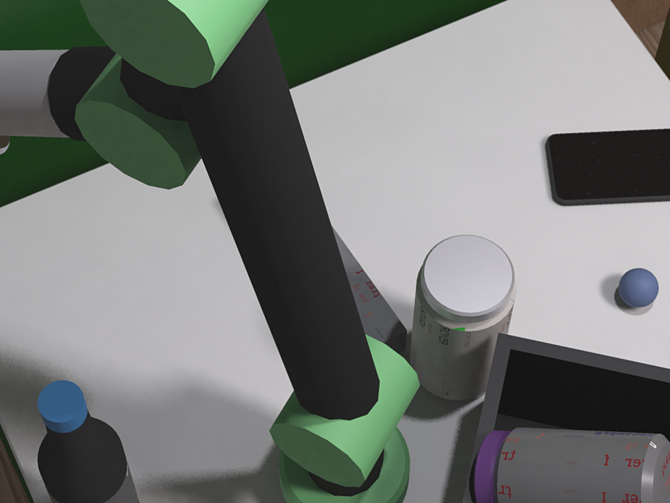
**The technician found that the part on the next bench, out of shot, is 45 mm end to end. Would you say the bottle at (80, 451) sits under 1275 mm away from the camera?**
yes

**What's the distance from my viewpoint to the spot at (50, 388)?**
1059 mm

